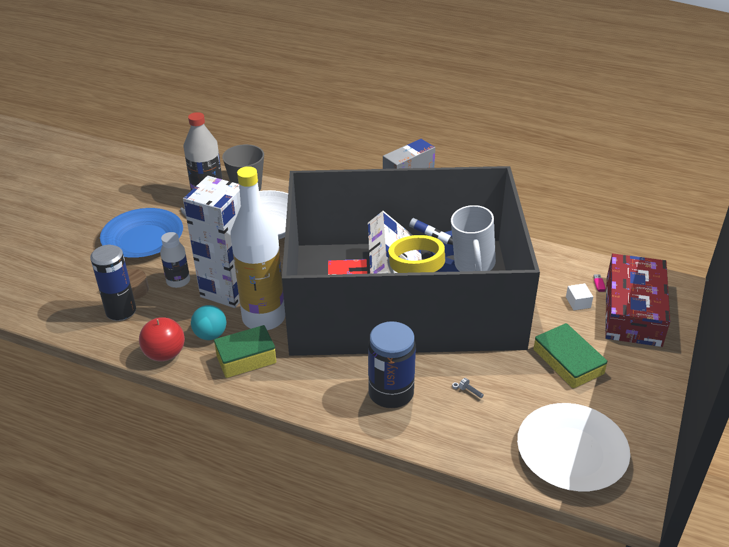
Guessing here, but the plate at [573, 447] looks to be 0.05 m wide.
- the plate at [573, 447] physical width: 0.16 m.
